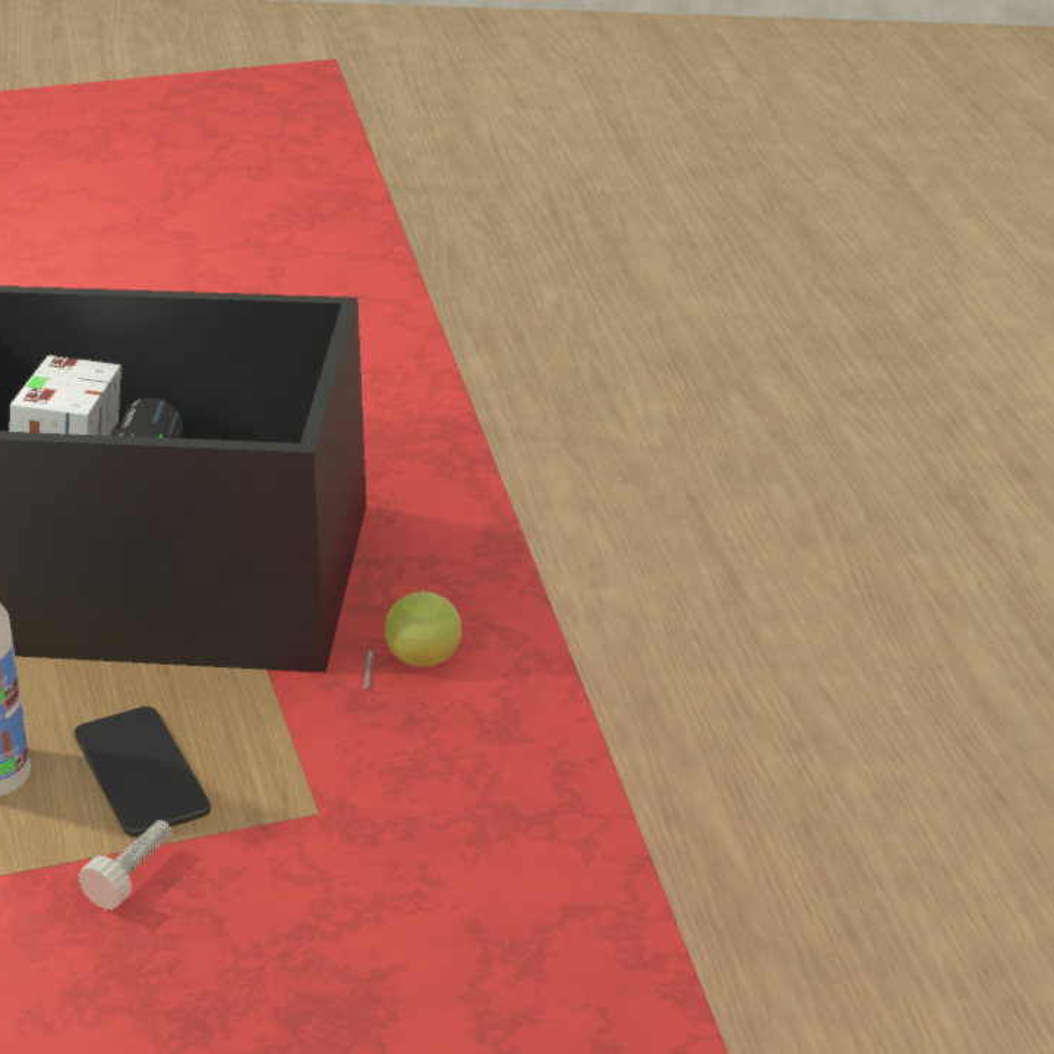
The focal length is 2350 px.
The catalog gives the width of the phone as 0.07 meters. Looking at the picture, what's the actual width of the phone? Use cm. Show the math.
Actual size ~ 7.0 cm, as given
Answer: 7.0 cm
